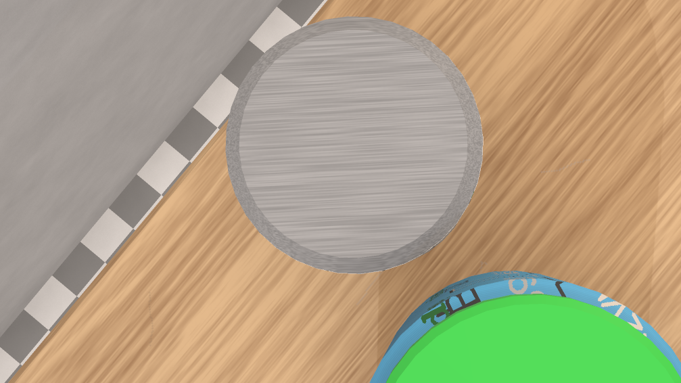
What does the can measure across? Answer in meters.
0.065
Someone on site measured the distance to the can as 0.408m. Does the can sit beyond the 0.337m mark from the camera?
yes
